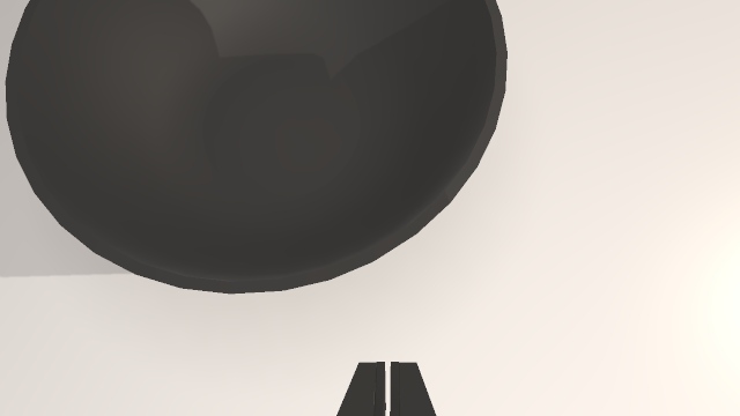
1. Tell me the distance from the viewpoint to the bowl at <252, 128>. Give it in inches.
8.4 inches
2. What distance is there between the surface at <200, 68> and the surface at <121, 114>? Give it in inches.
1.3 inches
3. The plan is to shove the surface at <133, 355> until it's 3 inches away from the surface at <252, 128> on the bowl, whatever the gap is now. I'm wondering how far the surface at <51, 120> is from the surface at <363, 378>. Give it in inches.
4.8 inches
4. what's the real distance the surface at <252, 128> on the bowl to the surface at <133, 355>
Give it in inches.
3.2 inches
